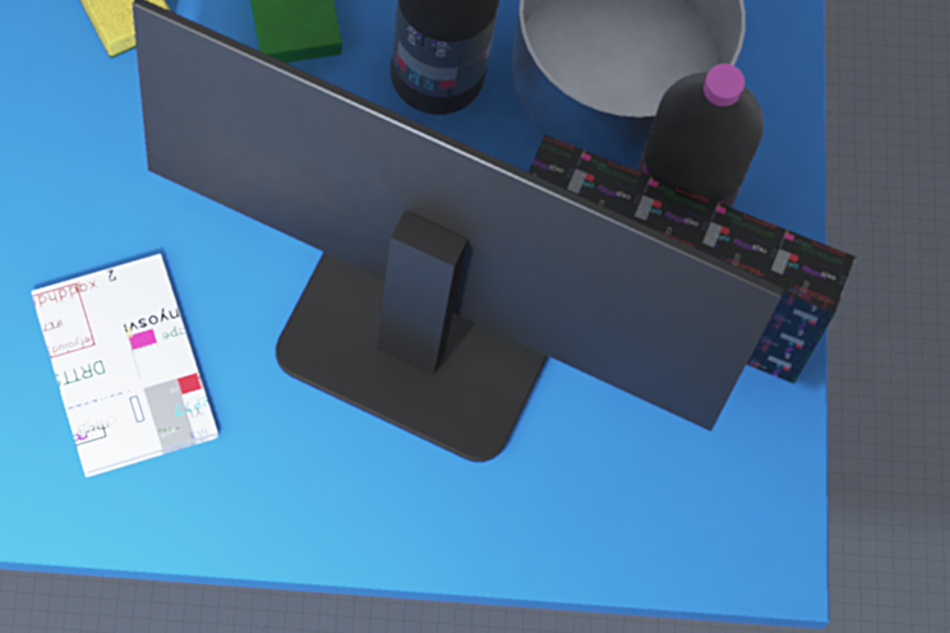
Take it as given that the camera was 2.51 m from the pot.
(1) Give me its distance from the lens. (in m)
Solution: 2.51
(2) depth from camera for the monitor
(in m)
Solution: 2.12
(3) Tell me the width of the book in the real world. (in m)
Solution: 0.12
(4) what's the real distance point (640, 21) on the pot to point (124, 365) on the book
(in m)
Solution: 0.58
